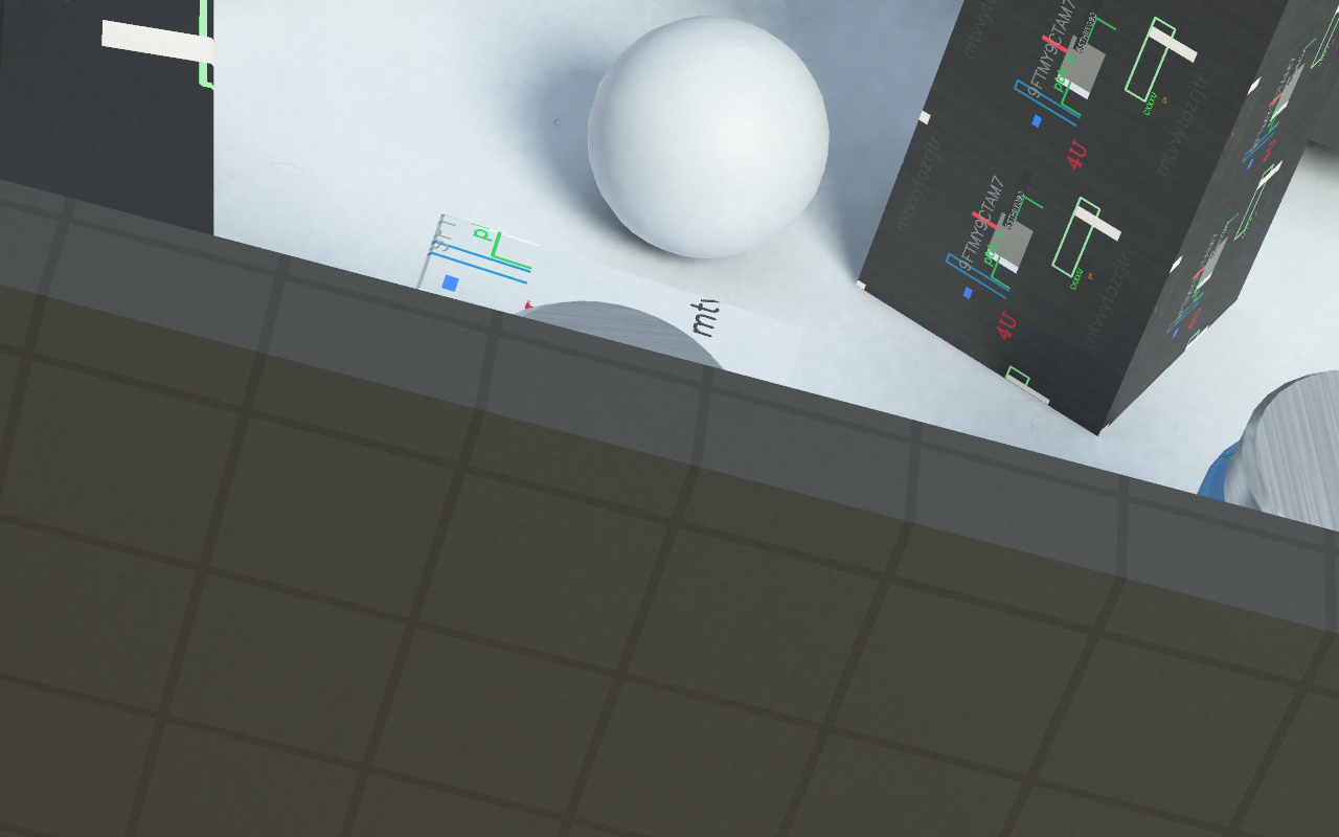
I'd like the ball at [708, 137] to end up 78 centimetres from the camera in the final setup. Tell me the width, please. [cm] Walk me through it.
Distance from the camera: about 108.4 cm
Edges: (611, 207), (805, 66)
Apparent span = sqrt((805 - 611)^2 + (207 - 66)^2) = 240 px
Focal length: about 4670 px
Physical span = distance from the camera * apparent span / focal length = 108.4 * 240 / 4670 = 5.6 cm
